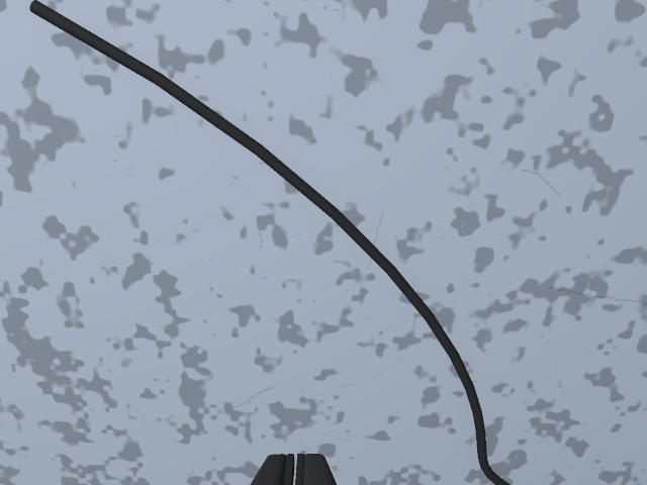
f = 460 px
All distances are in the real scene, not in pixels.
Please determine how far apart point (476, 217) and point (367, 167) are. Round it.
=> ~4 centimetres
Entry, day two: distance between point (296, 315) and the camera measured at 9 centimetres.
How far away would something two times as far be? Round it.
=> 18 centimetres
